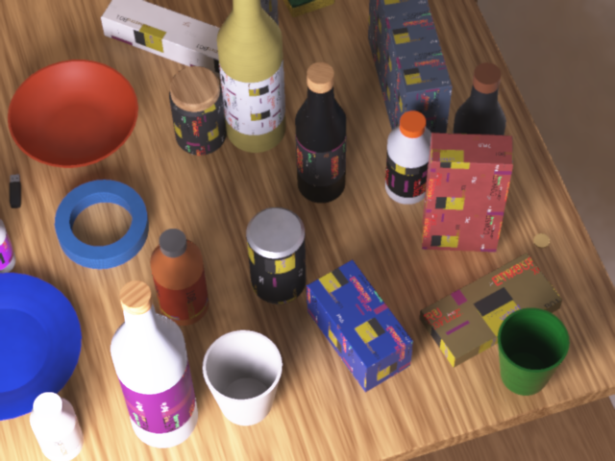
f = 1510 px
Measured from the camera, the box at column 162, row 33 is 195 centimeters away.
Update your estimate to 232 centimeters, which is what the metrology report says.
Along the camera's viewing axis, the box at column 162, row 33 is 232 centimeters out.
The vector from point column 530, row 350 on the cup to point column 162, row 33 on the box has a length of 75 centimeters.
